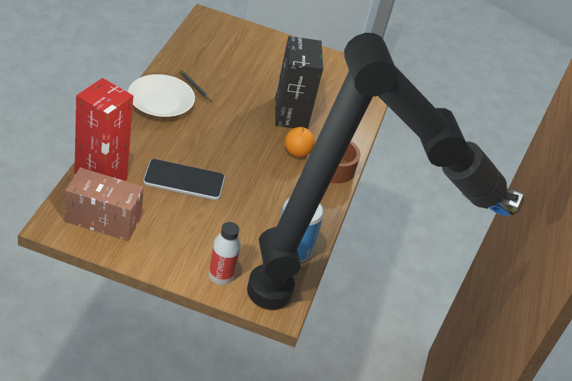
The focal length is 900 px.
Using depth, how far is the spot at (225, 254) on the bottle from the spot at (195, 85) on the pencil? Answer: 0.55 metres
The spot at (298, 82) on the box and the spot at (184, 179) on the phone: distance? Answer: 0.31 metres
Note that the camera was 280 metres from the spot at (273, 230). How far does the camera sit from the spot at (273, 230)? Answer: About 1.52 metres, going by the photo. Is 280 metres a typo?
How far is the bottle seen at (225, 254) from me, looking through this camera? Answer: 1.53 metres
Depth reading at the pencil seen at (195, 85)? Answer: 1.96 metres
